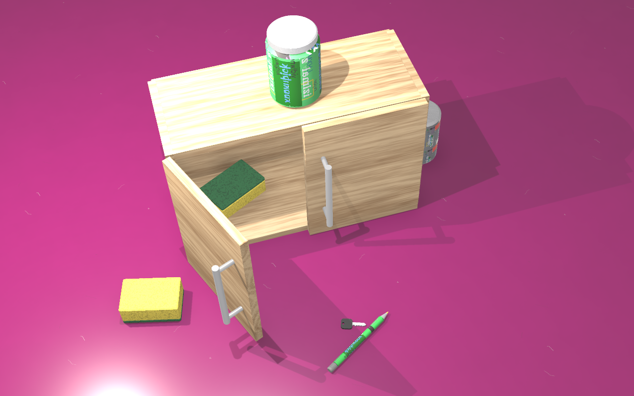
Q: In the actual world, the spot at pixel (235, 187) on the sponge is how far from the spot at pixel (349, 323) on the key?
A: Around 0.33 metres.
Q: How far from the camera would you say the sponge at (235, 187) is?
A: 1.49 metres from the camera.
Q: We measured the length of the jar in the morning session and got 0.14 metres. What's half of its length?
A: That comes to 0.07 metres.
